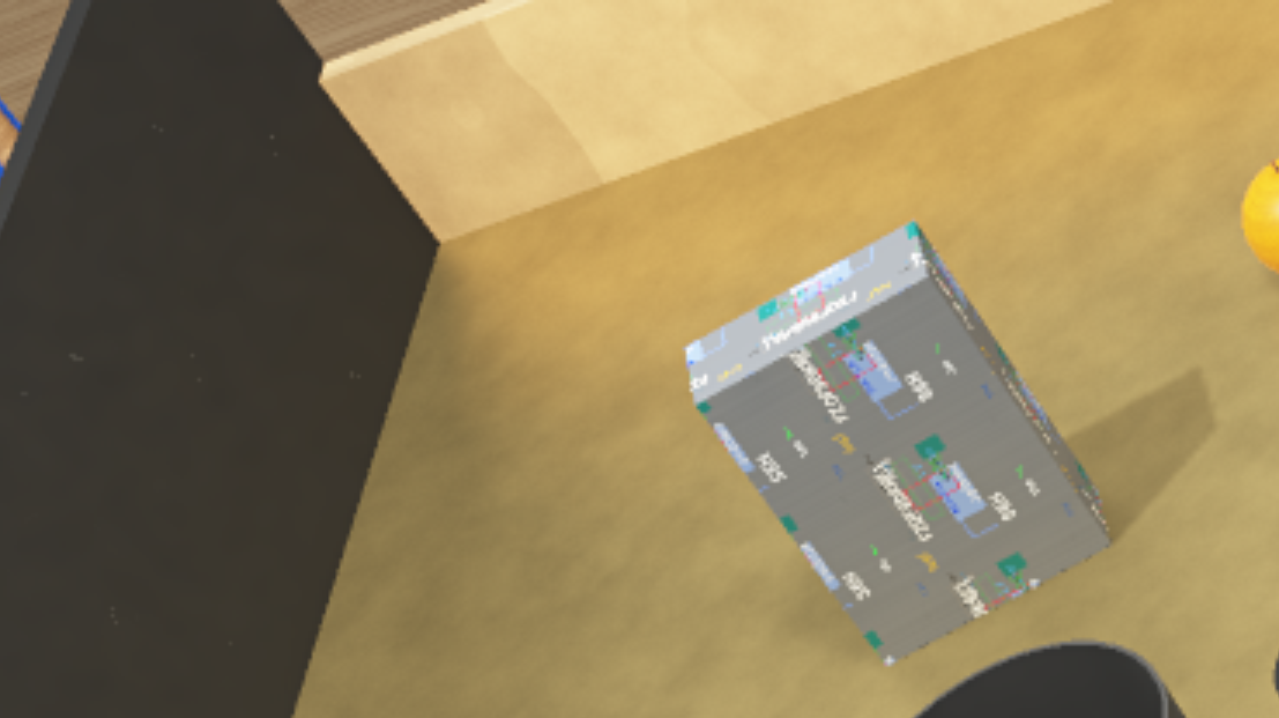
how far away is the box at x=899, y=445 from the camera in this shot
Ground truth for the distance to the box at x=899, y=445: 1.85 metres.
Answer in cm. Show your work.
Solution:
Distance from the camera = 185.0 cm (given)
No estimate is needed, so the answer is 185.0 cm.
